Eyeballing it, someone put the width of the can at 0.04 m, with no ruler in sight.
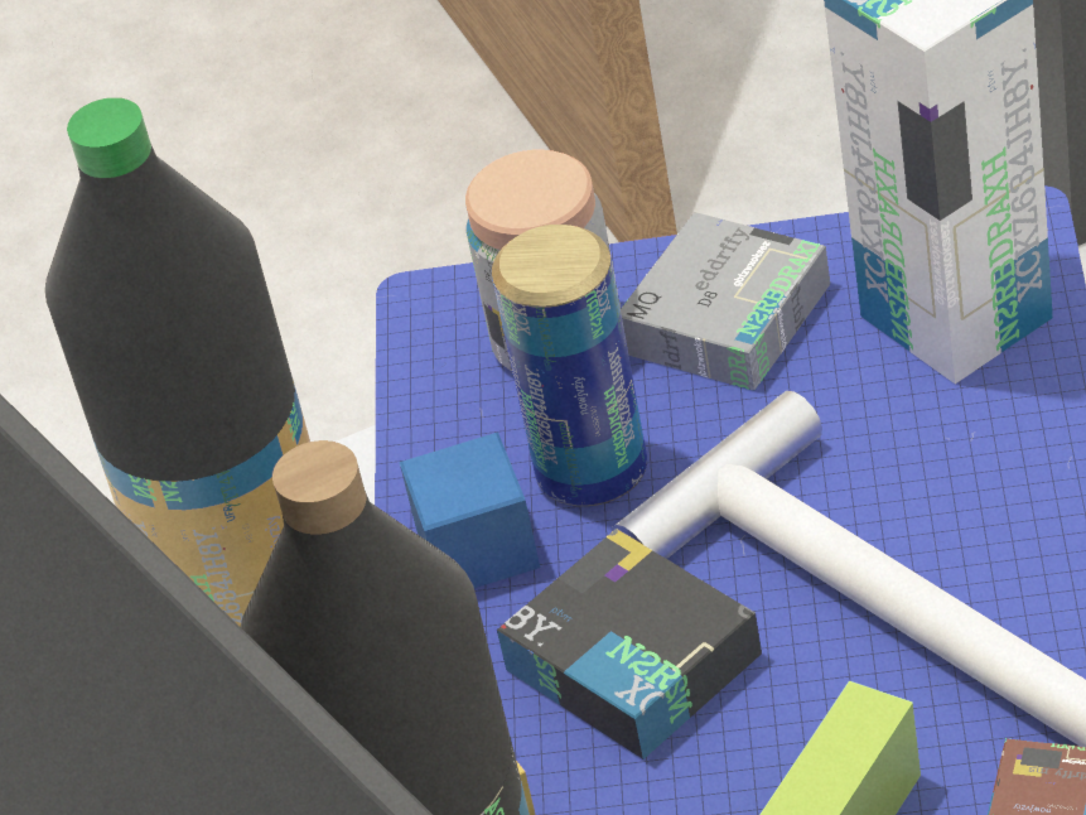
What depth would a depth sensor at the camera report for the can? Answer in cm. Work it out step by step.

True size ≈ 5.2 cm
Endpoints: (513, 377), (627, 353)
Size in pixels = sqrt((627 - 513)^2 + (377 - 353)^2) = 116 px
Focal length ≈ 3460 px
Depth = focal length * true size / size in pixels = 3460 * 5.2 / 116 = 155.1 cm
